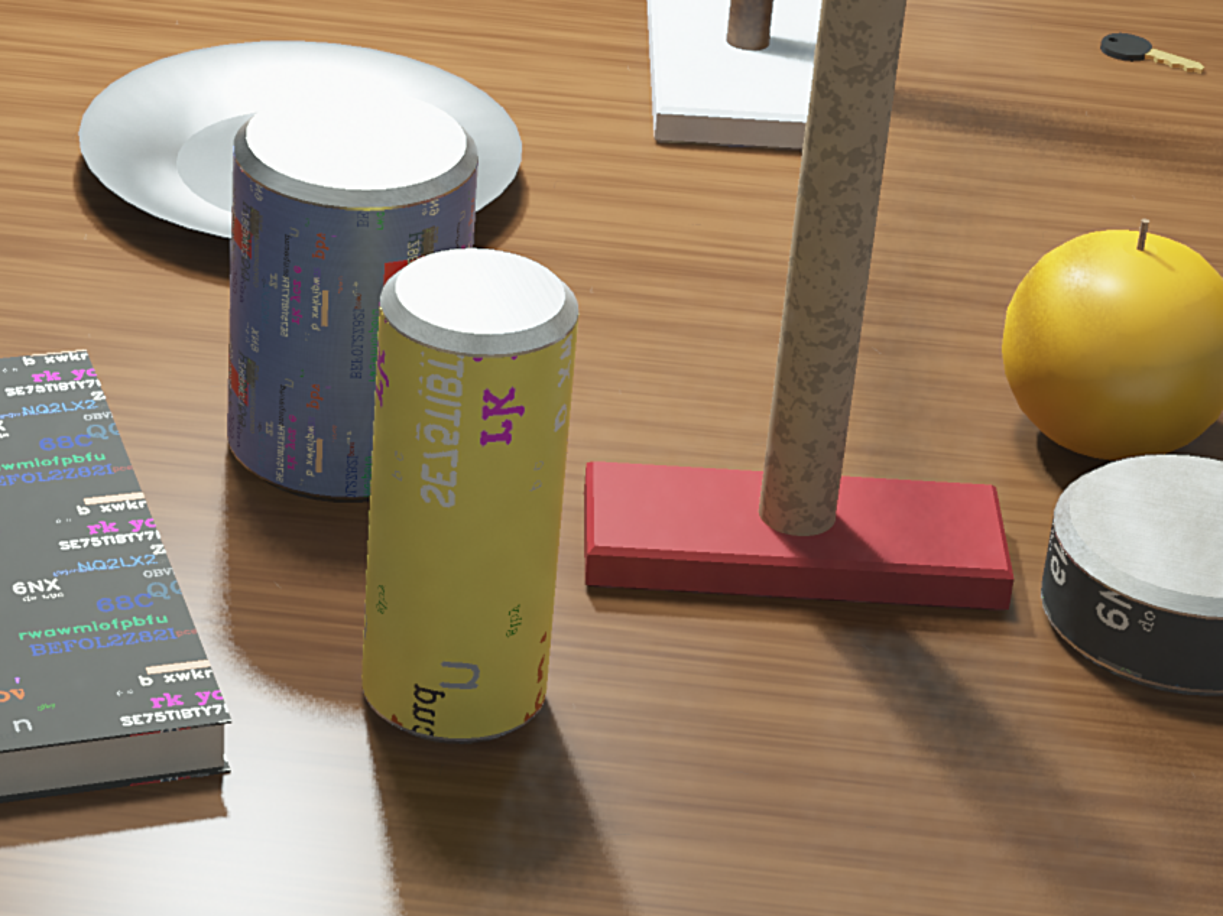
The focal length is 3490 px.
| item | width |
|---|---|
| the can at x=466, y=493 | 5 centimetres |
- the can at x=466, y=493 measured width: 5 centimetres
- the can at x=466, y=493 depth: 90 centimetres
